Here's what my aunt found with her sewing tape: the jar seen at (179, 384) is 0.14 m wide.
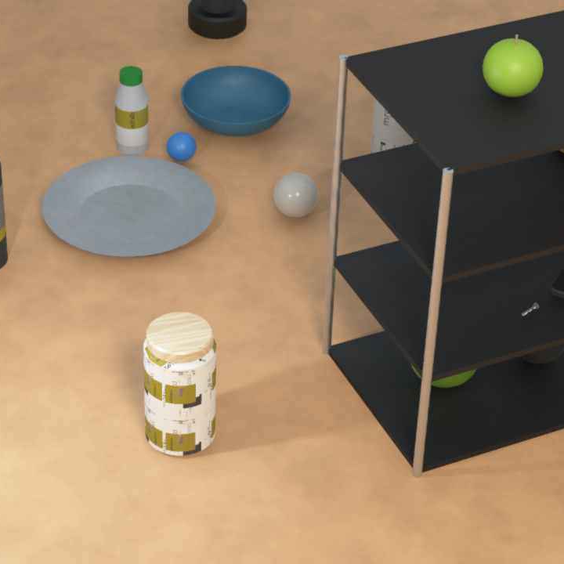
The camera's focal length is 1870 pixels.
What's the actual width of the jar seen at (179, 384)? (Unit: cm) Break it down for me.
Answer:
True size = 14.0 cm (your figure)
There's nothing to calculate: the width is 14.0 cm.
